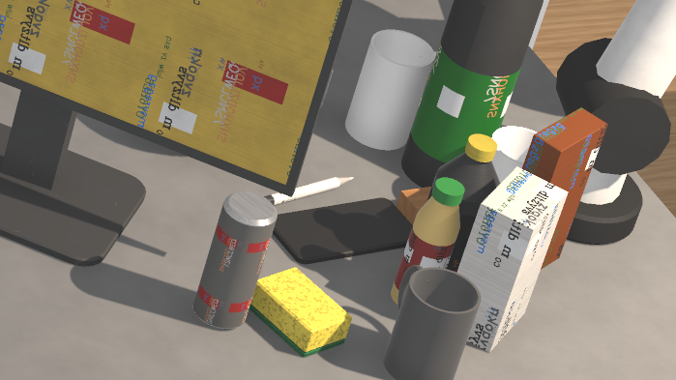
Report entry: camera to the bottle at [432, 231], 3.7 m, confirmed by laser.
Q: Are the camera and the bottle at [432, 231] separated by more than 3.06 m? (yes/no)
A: yes
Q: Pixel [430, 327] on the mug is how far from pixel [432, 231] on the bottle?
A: Straight line: 0.13 m.
